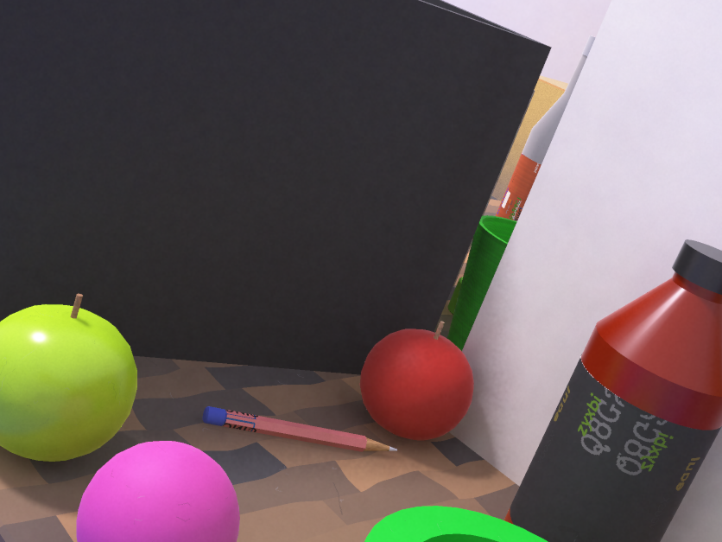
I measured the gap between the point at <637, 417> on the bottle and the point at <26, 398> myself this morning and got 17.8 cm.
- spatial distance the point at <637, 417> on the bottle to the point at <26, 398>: 17.8 cm
